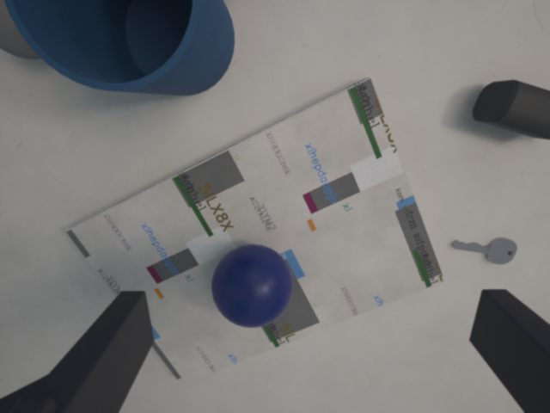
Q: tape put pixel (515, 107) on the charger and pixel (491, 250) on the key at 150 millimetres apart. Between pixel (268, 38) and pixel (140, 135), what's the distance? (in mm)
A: 142 millimetres.
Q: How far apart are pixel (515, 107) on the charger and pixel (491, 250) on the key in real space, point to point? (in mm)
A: 150 millimetres.
